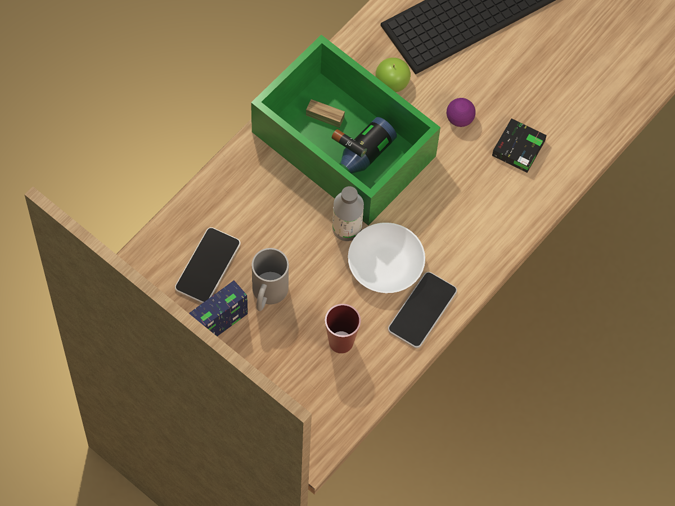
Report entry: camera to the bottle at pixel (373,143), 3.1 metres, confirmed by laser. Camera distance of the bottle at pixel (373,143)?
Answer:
The bottle at pixel (373,143) sits 3.1 metres from the camera.
